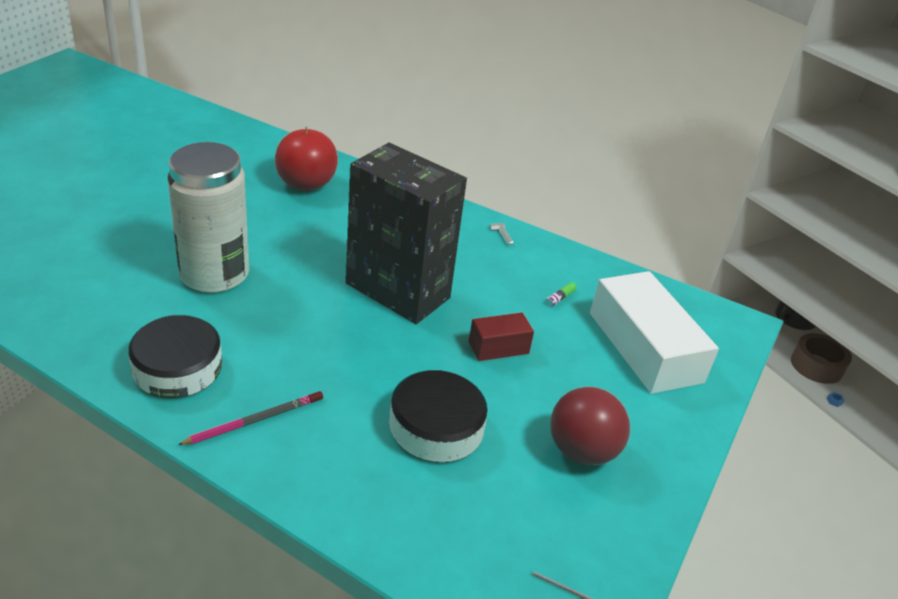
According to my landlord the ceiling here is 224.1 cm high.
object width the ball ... 6.4 cm
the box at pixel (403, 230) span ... 16.5 cm
